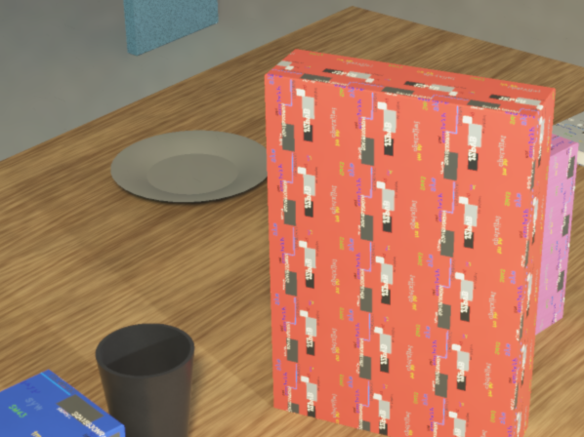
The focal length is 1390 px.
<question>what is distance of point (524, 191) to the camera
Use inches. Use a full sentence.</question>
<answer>Point (524, 191) is at a depth of 36.7 inches.</answer>
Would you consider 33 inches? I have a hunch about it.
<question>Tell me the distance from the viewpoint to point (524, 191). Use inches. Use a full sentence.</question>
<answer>Seen from the camera, point (524, 191) lies at a depth of 36.7 inches.</answer>
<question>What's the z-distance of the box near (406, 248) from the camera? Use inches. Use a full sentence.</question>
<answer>The z-distance from the camera to the box near (406, 248) is 39 inches.</answer>
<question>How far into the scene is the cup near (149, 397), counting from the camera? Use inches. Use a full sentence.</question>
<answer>The range from the camera to the cup near (149, 397) is 39.1 inches.</answer>
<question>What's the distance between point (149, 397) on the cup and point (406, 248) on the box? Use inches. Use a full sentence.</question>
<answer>Between point (149, 397) on the cup and point (406, 248) on the box, the distance is 8.3 inches.</answer>
